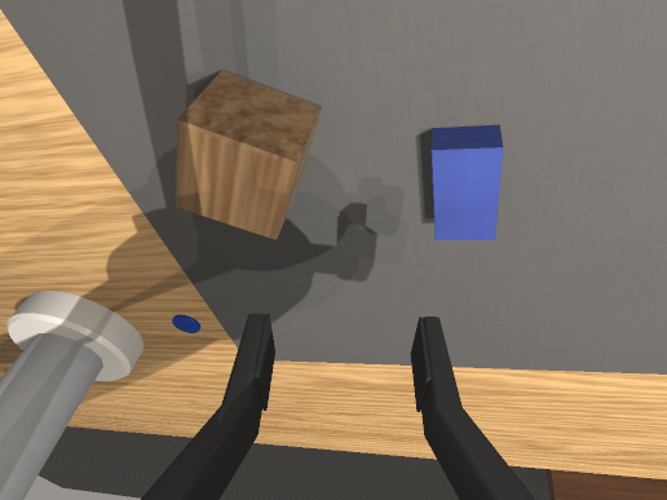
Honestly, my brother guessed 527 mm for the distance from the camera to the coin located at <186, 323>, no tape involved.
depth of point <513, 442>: 361 mm
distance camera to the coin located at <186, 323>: 317 mm
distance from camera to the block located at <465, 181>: 163 mm
